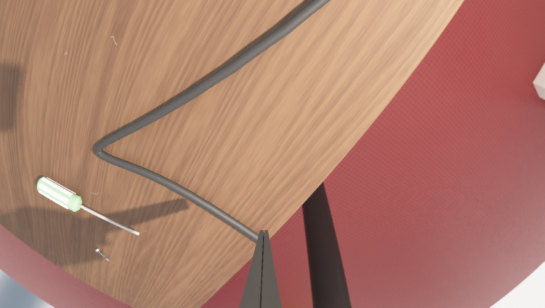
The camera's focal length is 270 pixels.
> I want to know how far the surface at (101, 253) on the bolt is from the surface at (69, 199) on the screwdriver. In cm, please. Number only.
9
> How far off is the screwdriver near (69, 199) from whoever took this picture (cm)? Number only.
20
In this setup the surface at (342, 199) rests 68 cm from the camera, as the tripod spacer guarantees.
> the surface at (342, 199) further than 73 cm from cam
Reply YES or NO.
NO.
